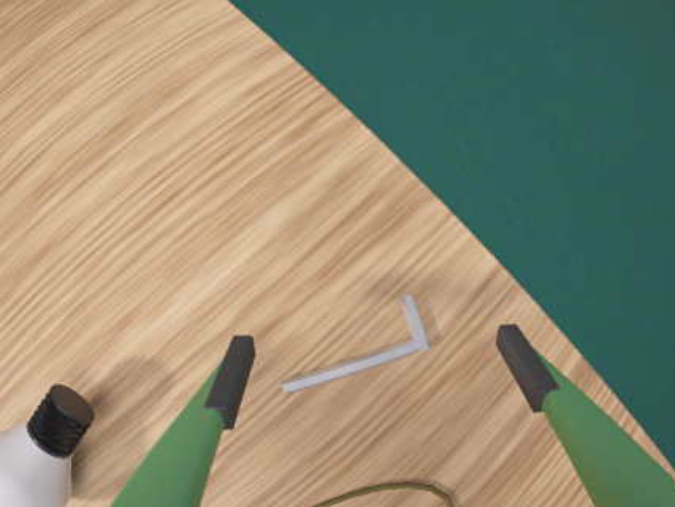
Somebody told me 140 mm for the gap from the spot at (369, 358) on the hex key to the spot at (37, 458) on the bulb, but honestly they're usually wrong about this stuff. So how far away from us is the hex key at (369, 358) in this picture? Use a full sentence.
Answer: The hex key at (369, 358) is at a depth of 185 mm.
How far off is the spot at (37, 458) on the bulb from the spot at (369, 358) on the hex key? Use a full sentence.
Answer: The Euclidean distance from the spot at (369, 358) on the hex key to the spot at (37, 458) on the bulb measures 165 mm.
